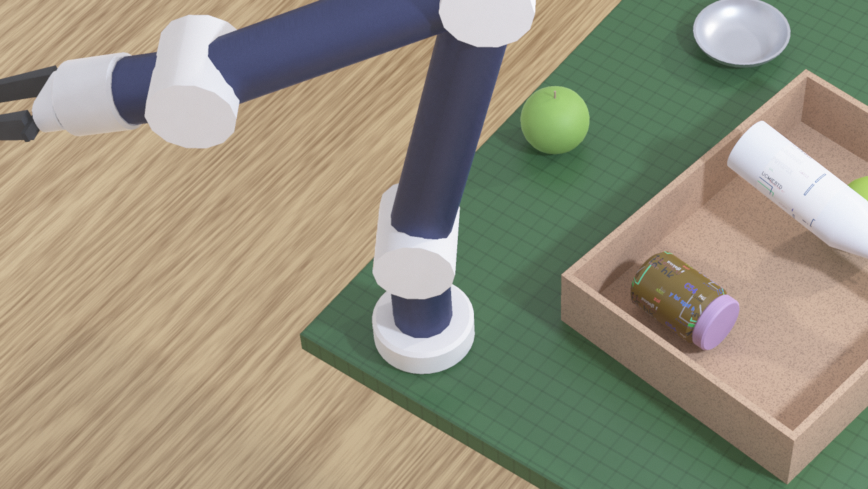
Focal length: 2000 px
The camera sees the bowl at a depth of 2.36 metres.
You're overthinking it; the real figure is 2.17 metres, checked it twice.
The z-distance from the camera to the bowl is 2.17 metres.
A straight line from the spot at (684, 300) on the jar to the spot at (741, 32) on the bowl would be 0.43 metres long.
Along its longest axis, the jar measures 0.1 metres.
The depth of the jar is 1.87 metres.
